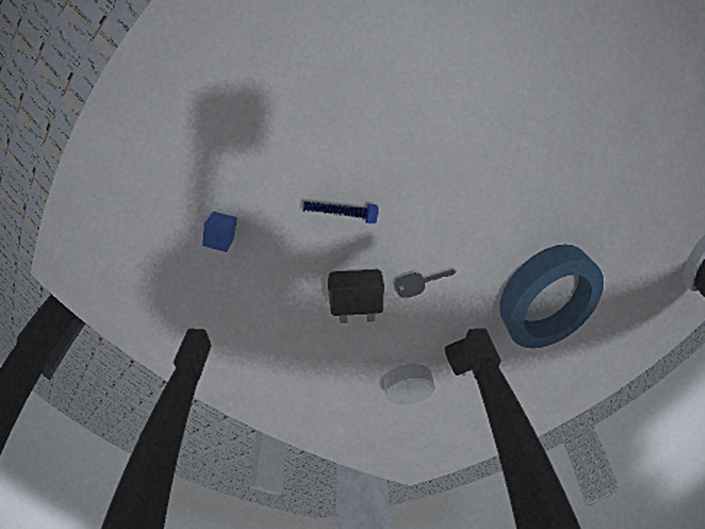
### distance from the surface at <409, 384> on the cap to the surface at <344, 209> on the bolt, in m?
0.195

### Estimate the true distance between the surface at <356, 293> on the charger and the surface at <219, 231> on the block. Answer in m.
0.104

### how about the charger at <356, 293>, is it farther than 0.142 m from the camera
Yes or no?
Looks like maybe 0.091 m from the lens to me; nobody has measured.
Yes.

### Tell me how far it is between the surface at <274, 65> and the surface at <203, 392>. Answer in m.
0.352

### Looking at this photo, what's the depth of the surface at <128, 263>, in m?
0.226

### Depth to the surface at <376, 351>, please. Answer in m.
0.294

